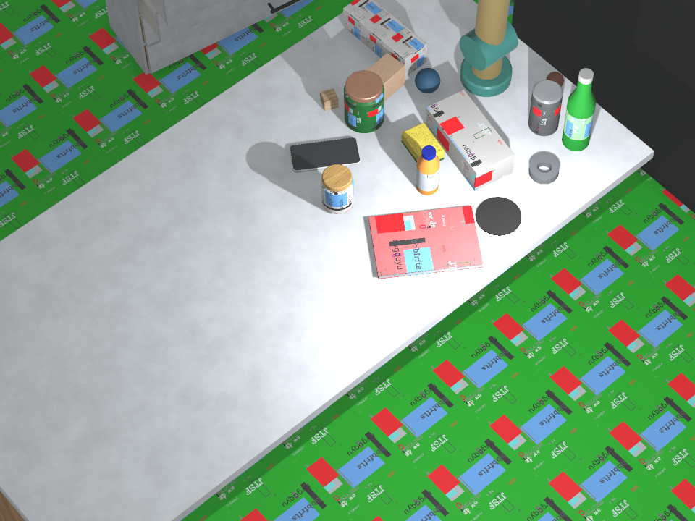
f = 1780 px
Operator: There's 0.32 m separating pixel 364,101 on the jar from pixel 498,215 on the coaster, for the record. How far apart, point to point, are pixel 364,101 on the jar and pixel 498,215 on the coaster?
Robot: 0.32 m
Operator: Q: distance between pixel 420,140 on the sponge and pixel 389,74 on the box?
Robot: 0.15 m
